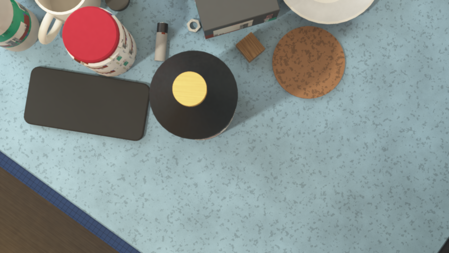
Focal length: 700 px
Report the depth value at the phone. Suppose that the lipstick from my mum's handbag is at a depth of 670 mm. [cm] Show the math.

Real size: about 15.8 cm
Edge pixels: (27, 94), (146, 113)
Size in pixels = sqrt((146 - 27)^2 + (113 - 94)^2) = 121 px
Distance from the camera = focal length * real size / size in pixels = 700 * 15.8 / 121 = 91.4 cm
